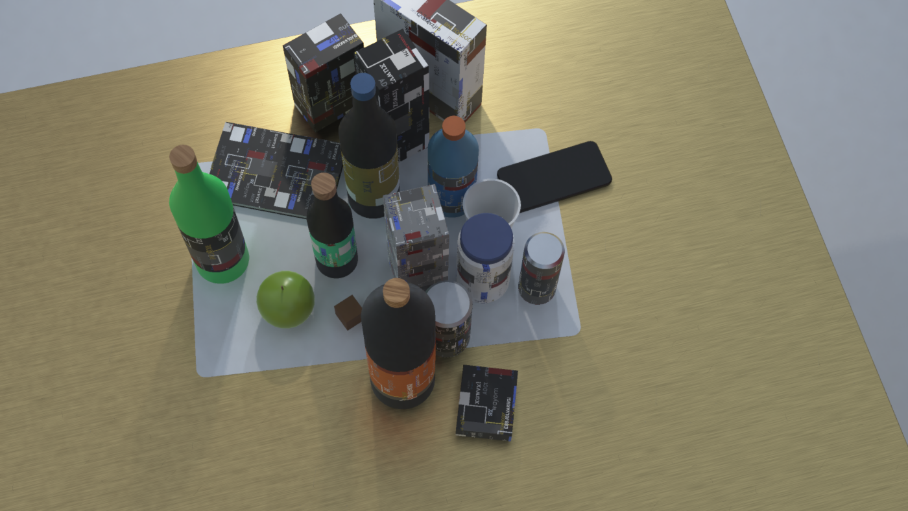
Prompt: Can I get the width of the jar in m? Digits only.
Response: 0.07

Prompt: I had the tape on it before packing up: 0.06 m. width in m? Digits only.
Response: 0.06

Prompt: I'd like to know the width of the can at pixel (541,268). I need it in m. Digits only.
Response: 0.04

